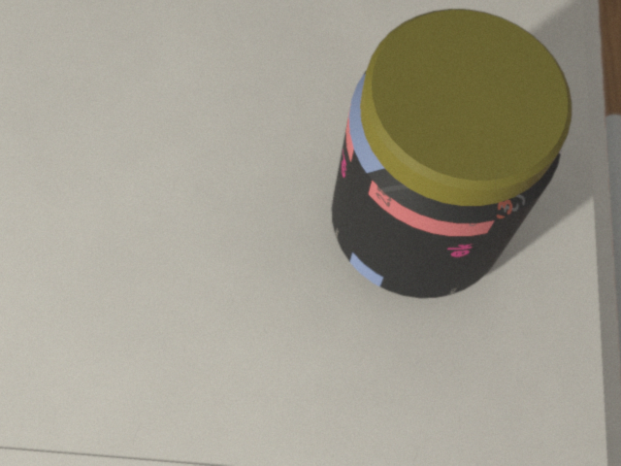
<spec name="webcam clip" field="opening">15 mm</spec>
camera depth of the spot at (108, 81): 371 mm
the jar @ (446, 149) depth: 259 mm
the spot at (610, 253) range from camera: 366 mm
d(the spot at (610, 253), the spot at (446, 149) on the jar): 141 mm
